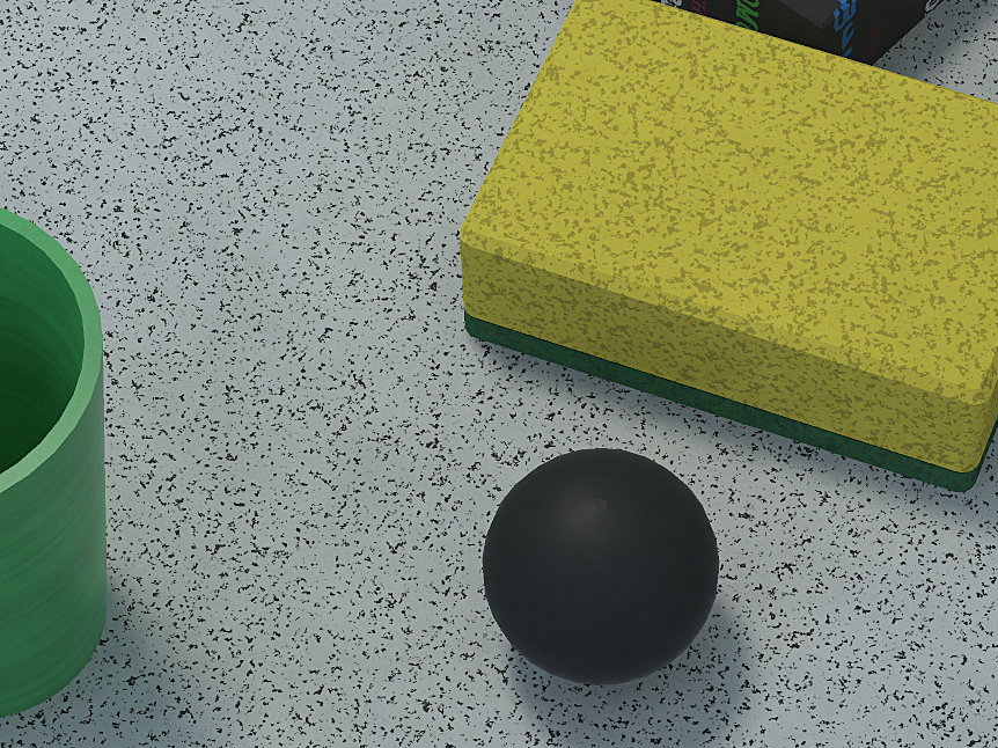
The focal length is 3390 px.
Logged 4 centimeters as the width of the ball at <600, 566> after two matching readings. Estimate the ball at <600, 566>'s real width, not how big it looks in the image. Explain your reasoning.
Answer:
Real span ≈ 4.0 cm, as given
No estimate is needed, so the answer is 4.0 cm.
